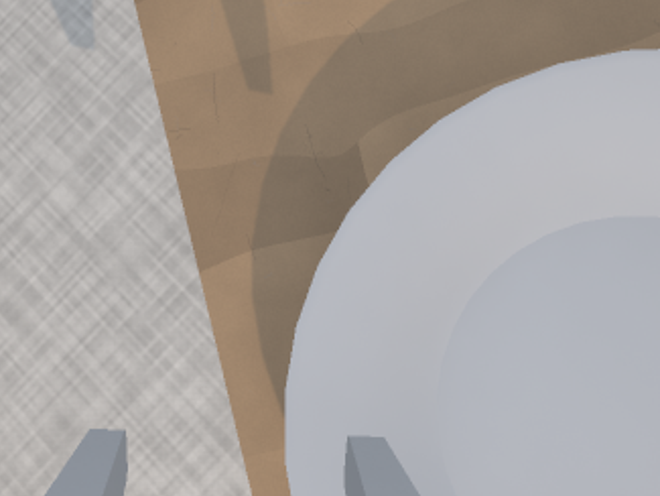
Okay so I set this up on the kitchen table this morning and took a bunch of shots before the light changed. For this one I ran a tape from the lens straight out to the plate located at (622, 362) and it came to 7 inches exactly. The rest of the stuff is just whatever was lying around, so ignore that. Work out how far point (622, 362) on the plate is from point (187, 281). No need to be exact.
5 inches

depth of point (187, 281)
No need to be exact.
7 inches

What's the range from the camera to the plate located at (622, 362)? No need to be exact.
7 inches

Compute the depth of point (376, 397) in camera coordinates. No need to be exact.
7 inches

